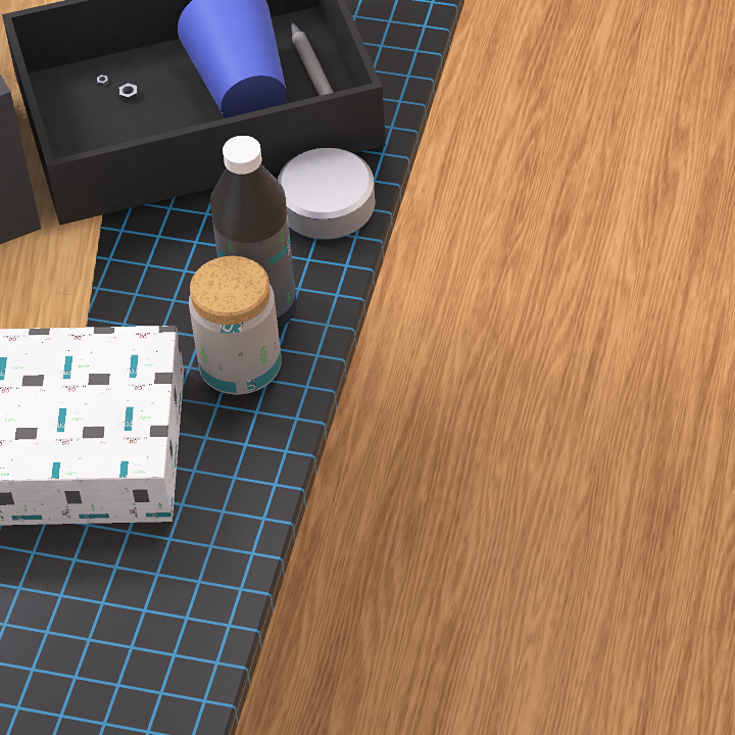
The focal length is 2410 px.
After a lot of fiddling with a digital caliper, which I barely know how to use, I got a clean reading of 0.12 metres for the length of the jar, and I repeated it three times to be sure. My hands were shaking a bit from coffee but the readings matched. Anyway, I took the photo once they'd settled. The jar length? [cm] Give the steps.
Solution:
Physical span ~ 12.0 cm, as given
No estimate is needed, so the answer is 12.0 cm.
